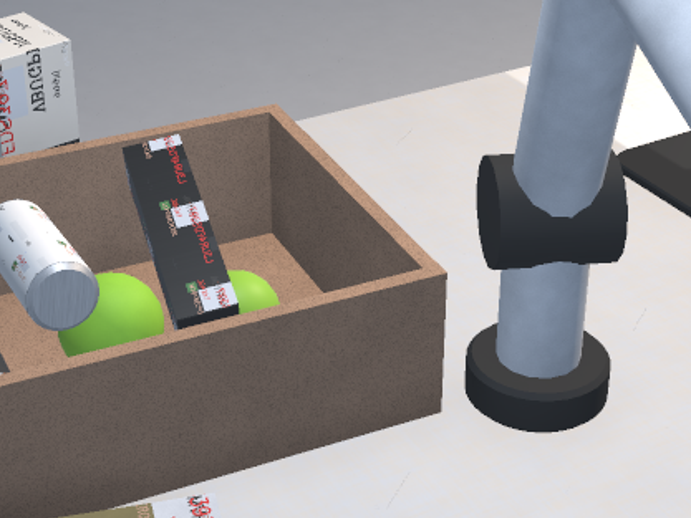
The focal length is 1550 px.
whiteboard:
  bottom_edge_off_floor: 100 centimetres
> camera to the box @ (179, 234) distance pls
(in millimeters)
The range from the camera to the box @ (179, 234) is 1130 mm.
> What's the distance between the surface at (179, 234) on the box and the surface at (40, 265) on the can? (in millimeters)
Measured in 3D, the distance from the surface at (179, 234) on the box to the surface at (40, 265) on the can is 106 mm.
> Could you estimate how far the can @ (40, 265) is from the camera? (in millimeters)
The can @ (40, 265) is at a depth of 1083 mm.
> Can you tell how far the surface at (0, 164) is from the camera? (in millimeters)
Measured from the camera, the surface at (0, 164) is 1211 mm away.
